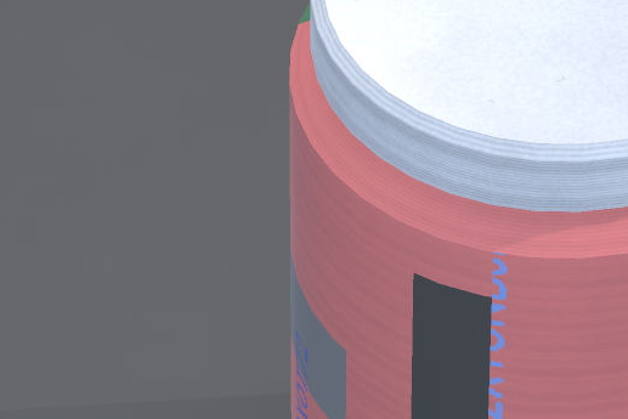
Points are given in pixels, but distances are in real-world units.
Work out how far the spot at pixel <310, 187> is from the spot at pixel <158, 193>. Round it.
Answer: ~16 cm
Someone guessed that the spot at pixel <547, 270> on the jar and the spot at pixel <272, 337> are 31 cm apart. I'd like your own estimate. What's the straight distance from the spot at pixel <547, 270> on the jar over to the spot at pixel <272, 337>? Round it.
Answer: Estimated: 16 cm.
